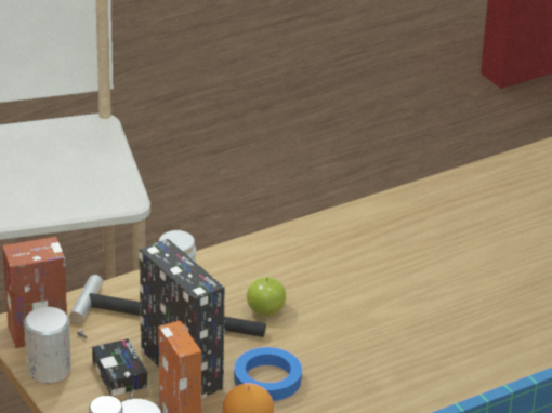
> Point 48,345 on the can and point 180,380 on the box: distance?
0.27 meters
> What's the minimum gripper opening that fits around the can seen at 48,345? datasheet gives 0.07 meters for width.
0.07 meters
